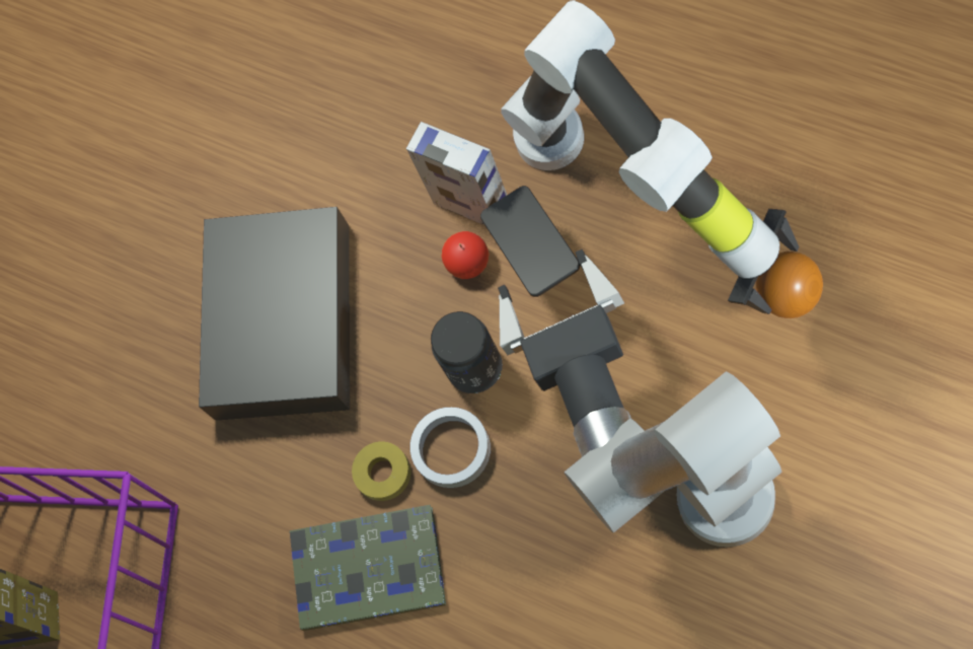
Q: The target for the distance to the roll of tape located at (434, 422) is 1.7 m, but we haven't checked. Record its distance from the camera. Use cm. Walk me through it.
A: Physical size ≈ 10.1 cm
Edge pixels: (422, 419), (478, 475)
Size in the image = √((478 - 422)² + (475 - 419)²) = 79 px
Focal length ≈ 1630 px
Distance = focal length · physical size / size in the image = 1630 · 10.1 / 79 = 208.4 cm
